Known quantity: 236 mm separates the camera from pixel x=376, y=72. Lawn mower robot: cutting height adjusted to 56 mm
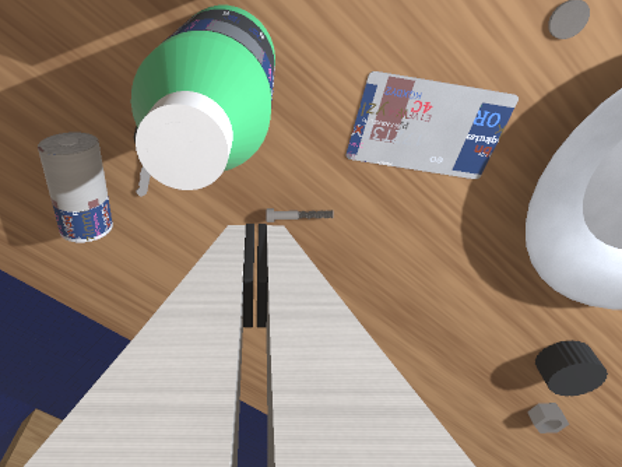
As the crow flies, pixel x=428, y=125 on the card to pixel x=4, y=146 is 262 mm.
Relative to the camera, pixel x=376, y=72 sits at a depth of 236 mm.
